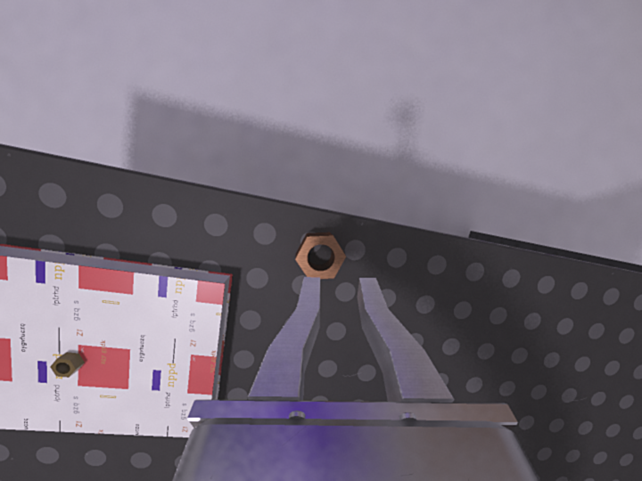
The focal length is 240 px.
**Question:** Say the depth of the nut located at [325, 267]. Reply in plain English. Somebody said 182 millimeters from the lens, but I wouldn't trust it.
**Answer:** The camera is 219 millimeters from the nut located at [325, 267].

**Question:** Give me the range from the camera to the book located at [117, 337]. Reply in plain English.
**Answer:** Roughly 199 millimeters from the viewpoint.

